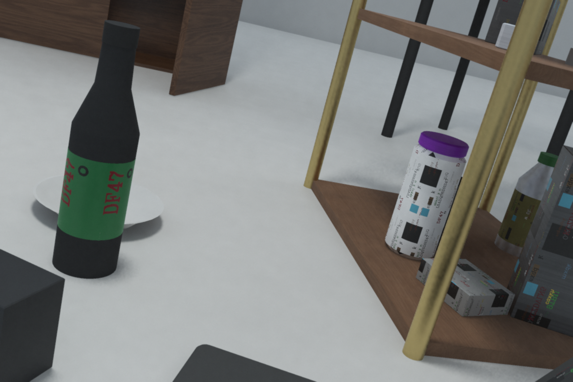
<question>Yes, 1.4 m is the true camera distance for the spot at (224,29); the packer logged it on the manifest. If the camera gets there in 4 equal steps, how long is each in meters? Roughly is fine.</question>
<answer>0.35 m</answer>
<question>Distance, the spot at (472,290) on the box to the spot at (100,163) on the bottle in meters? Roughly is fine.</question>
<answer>0.36 m</answer>
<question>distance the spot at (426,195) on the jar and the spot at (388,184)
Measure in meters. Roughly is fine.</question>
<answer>0.35 m</answer>
